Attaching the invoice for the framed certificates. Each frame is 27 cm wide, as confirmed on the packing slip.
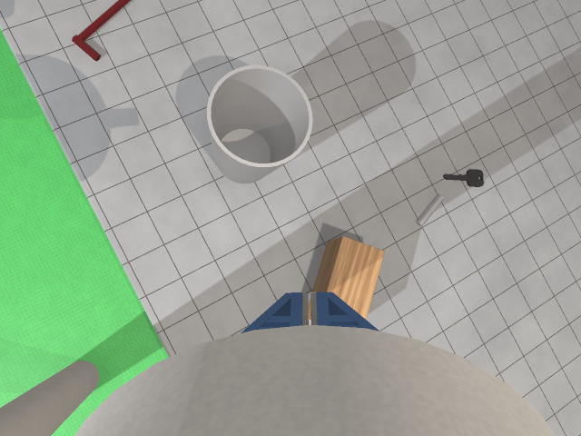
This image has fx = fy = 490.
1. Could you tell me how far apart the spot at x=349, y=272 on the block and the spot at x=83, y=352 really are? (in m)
About 1.081 m
